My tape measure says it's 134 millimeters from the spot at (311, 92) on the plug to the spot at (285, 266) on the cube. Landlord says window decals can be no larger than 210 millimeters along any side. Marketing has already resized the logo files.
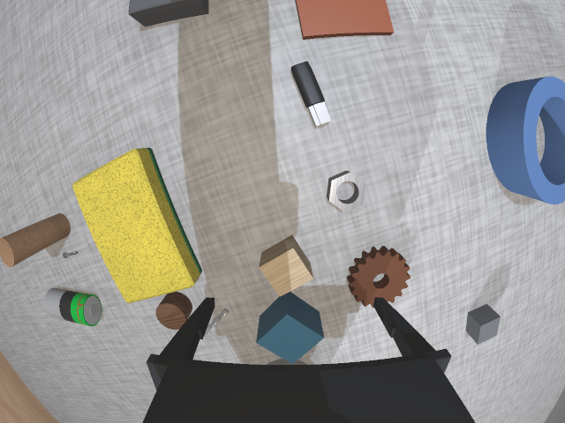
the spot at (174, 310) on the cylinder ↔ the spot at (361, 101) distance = 246 millimeters
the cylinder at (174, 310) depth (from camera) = 235 millimeters
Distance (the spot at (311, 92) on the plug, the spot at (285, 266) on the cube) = 134 millimeters
